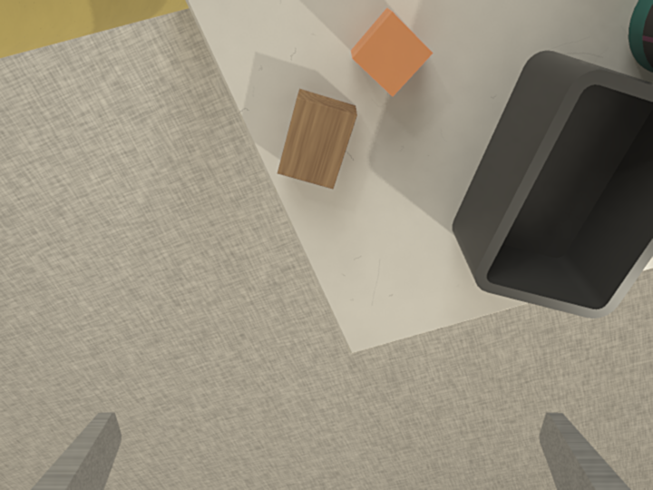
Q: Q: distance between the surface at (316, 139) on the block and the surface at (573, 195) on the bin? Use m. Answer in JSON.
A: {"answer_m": 0.173}
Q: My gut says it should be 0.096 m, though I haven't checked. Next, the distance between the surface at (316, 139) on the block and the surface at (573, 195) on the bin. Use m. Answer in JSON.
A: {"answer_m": 0.173}
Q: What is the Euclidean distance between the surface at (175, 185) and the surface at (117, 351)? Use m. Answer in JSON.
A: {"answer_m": 0.528}
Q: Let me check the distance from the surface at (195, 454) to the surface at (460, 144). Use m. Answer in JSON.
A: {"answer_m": 1.481}
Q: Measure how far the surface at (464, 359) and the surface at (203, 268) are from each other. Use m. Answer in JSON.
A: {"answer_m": 0.721}
